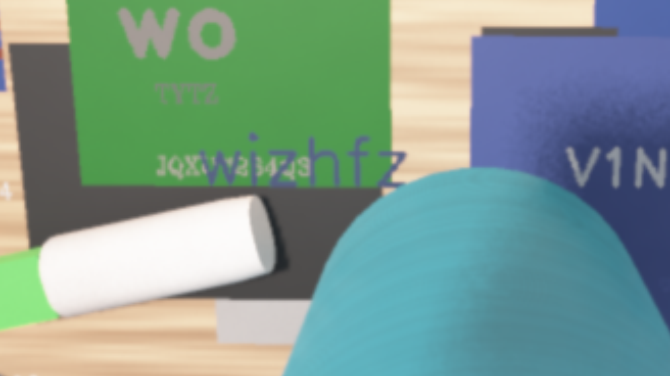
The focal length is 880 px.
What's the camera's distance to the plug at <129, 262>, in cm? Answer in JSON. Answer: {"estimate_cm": 16.6}
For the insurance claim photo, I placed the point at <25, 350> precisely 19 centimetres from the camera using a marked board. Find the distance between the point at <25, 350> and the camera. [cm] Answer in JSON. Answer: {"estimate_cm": 19}
